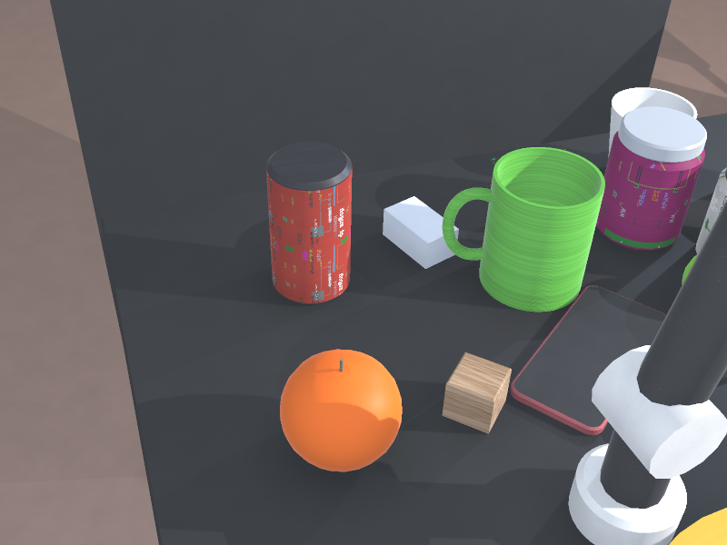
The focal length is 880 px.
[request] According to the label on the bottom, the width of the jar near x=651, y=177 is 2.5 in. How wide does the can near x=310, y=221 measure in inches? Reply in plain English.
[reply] 2.1 in
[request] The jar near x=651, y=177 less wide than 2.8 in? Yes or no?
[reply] yes
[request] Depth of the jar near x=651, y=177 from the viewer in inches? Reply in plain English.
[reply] 24.4 in from the camera.
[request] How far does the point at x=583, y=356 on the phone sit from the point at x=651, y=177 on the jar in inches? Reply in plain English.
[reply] I get 5.7 in.
